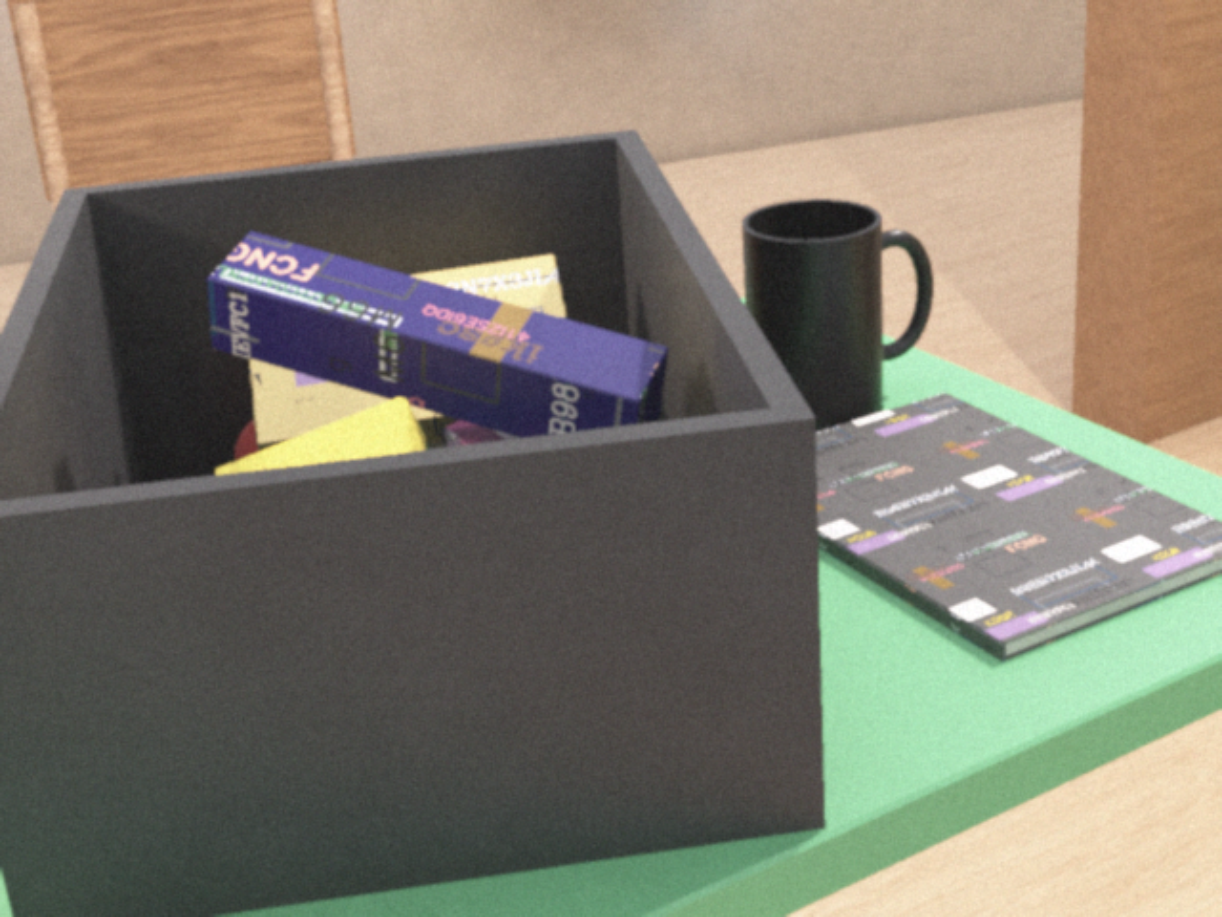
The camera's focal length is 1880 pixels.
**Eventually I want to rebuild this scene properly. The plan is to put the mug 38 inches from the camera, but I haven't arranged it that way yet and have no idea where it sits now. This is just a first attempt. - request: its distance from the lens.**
39.6 inches

